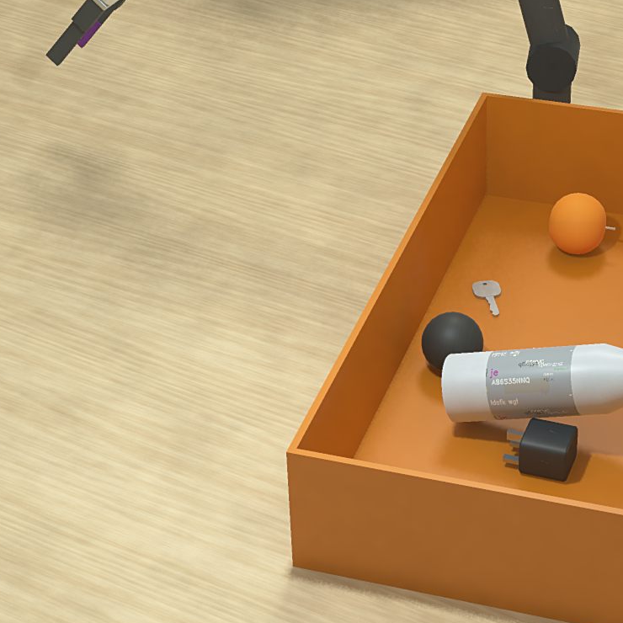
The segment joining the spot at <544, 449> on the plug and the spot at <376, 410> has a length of 0.2 m.
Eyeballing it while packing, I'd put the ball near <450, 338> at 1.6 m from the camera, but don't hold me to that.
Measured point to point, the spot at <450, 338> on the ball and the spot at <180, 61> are 0.7 m apart.
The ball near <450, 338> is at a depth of 1.7 m.
